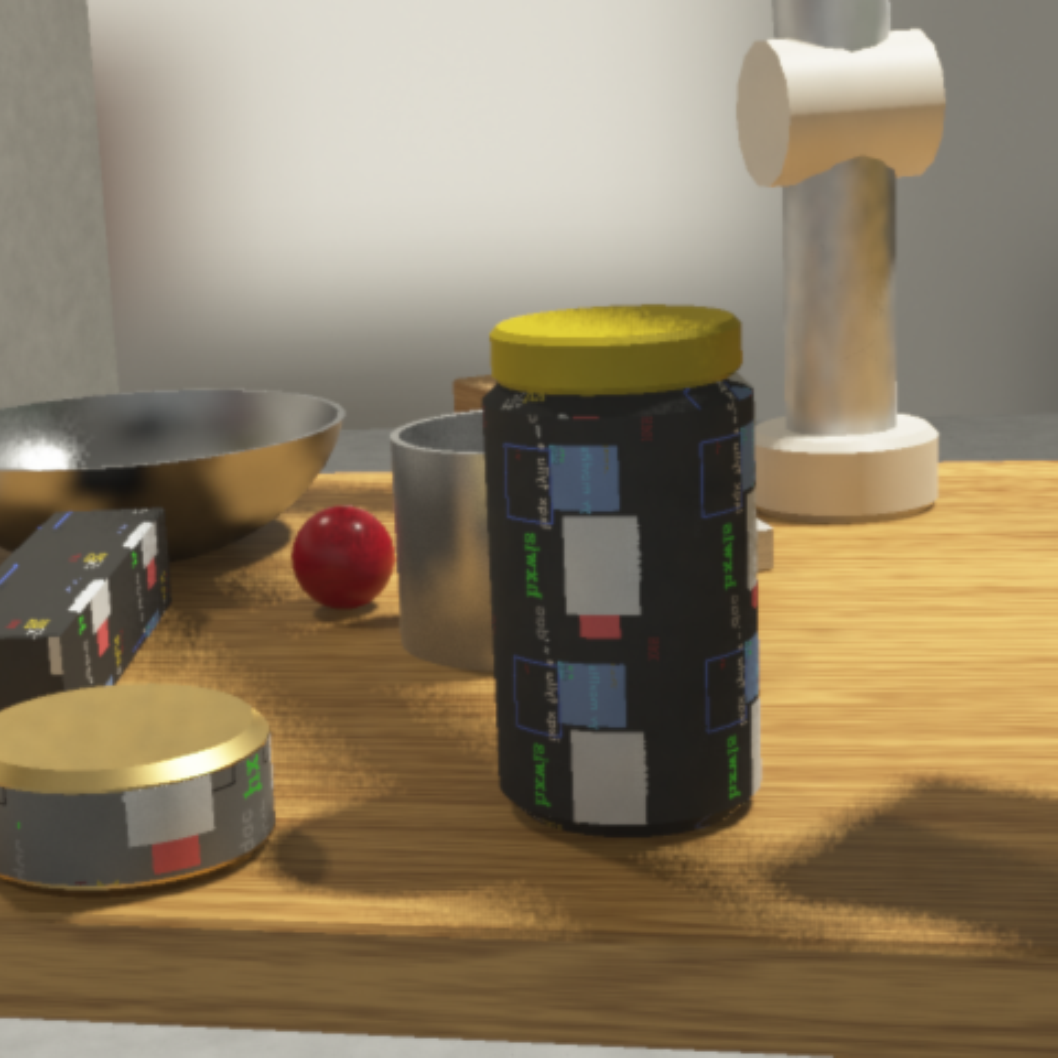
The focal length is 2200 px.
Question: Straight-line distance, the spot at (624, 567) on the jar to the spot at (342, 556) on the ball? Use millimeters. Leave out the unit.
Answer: 264

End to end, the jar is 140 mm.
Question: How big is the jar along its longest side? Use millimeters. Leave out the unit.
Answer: 140

